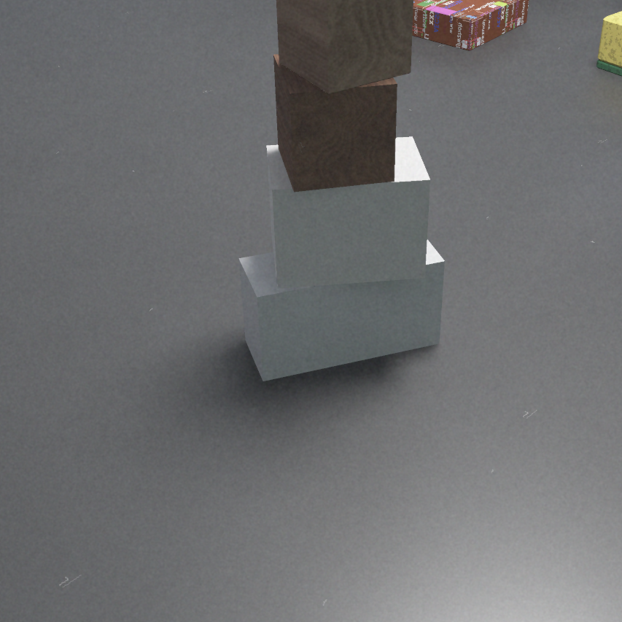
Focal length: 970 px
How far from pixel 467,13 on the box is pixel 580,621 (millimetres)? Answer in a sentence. Pixel 467,13 on the box and pixel 580,621 are 581mm apart.
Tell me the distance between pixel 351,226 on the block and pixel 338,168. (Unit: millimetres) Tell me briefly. Straight-line distance, pixel 351,226 on the block to pixel 338,168: 30mm.
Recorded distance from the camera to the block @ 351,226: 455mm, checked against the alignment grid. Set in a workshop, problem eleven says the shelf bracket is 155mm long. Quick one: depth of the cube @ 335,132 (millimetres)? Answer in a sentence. The camera sees the cube @ 335,132 at a depth of 425mm.
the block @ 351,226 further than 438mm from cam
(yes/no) Yes.
